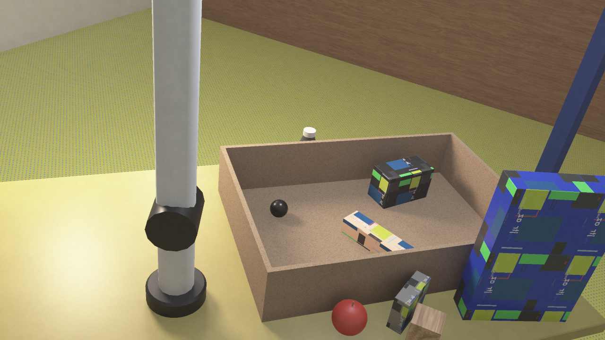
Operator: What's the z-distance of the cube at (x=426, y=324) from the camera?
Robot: 92.3 centimeters
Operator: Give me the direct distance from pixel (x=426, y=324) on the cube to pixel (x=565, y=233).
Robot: 27.9 centimeters
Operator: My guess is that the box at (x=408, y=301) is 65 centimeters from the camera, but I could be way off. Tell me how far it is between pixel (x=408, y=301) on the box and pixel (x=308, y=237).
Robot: 29.1 centimeters
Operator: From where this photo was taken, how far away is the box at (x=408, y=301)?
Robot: 93.1 centimeters
